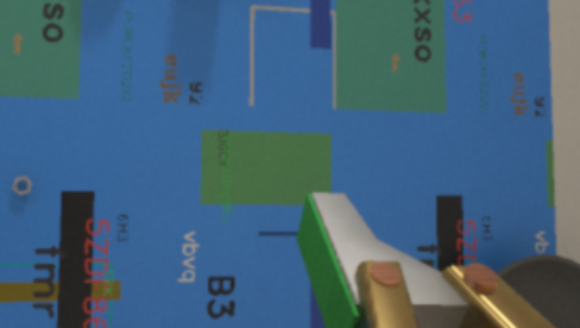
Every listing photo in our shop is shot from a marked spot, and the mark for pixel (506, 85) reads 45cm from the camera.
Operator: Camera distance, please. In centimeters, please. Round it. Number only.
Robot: 45
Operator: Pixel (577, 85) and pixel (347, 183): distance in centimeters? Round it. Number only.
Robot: 19
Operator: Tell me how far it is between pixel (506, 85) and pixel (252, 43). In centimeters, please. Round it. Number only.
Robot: 18
